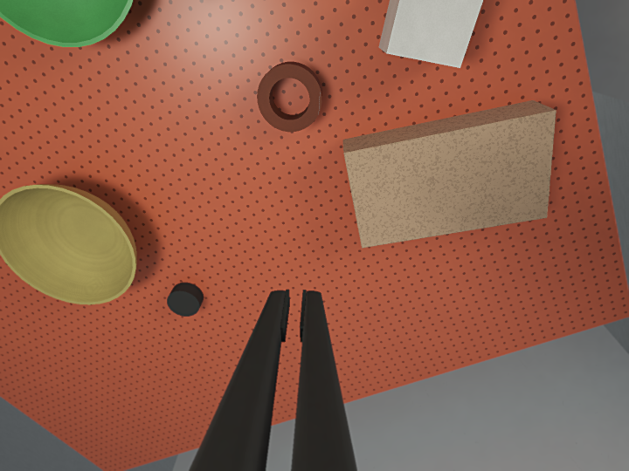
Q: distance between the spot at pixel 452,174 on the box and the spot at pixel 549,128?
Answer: 3 inches
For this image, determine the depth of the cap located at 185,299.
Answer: 16.3 inches
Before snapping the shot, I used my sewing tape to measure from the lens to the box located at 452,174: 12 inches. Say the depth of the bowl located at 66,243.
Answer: 15.6 inches
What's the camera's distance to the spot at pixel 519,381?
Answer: 22 inches
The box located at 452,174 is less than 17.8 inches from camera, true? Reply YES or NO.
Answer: YES
